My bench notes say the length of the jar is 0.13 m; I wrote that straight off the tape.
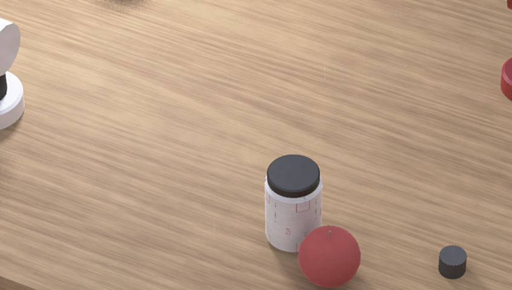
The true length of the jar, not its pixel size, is 0.13 m.
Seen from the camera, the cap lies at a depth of 2.72 m.
